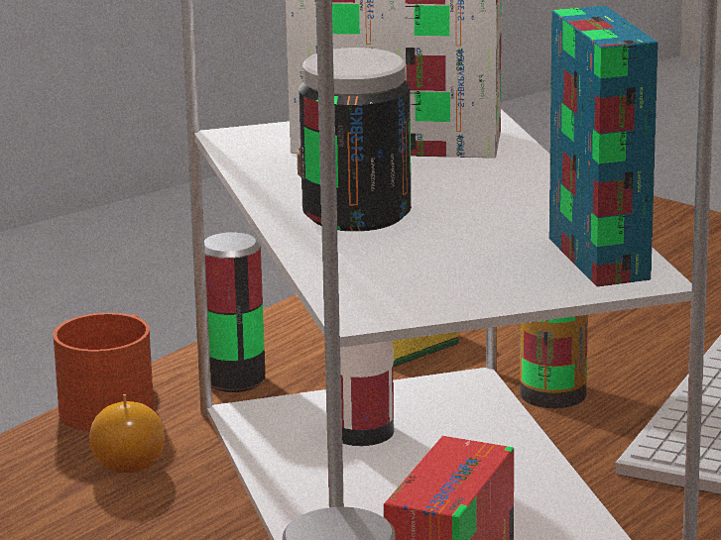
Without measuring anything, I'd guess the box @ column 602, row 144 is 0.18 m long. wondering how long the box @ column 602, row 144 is roughly 0.2 m
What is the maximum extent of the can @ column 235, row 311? roughly 0.14 m
